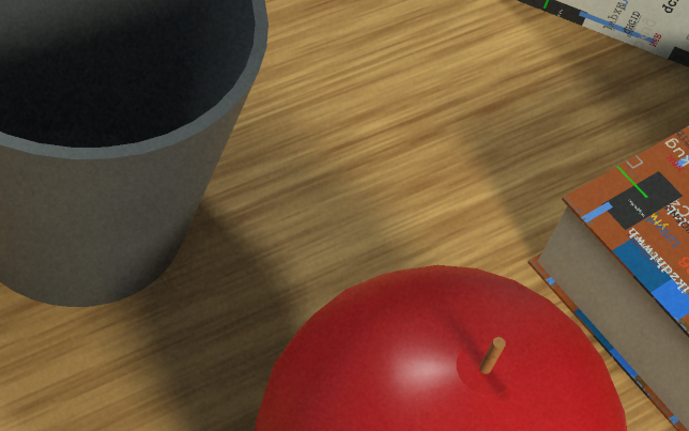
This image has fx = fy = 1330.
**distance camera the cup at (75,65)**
13.8 in

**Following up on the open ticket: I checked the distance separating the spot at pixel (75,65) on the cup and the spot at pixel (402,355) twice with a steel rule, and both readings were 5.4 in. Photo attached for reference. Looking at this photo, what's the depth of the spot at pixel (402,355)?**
10.2 in

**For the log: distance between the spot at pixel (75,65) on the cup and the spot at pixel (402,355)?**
5.4 in

